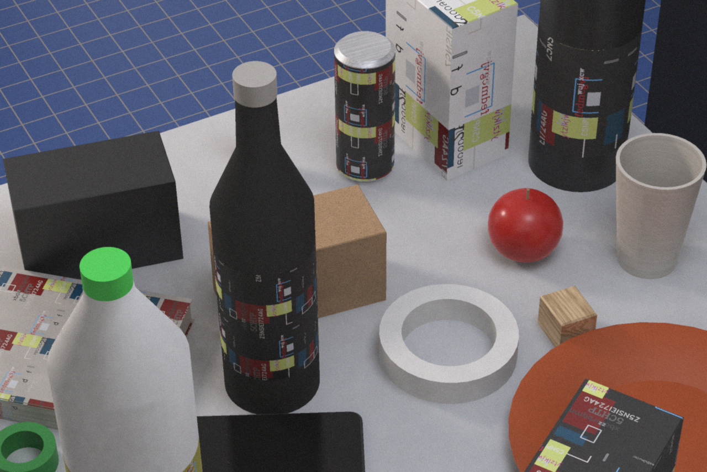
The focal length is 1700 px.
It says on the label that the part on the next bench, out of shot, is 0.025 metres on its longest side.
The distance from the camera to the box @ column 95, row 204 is 1.39 metres.
